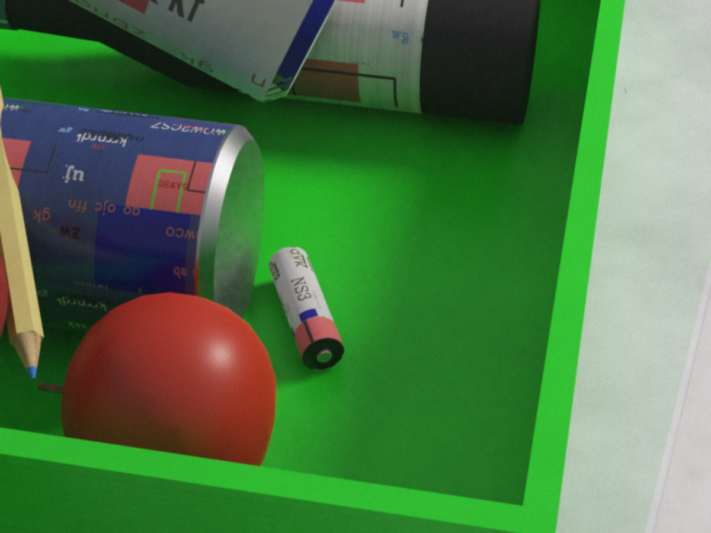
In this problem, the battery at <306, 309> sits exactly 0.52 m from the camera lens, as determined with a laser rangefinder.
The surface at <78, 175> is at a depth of 0.48 m.
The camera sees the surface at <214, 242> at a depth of 0.48 m.
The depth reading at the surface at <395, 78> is 0.6 m.
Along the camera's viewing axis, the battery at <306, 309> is 0.52 m out.
